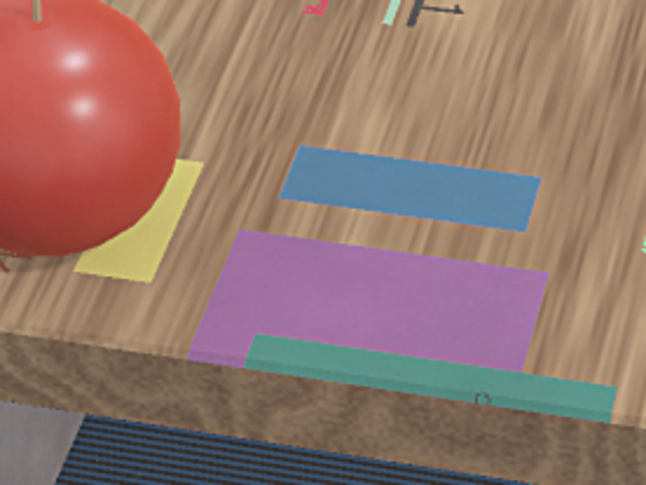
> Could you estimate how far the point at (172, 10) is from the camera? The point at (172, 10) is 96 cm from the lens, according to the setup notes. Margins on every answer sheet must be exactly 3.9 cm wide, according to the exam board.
96 cm
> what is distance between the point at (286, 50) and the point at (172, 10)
4.5 cm
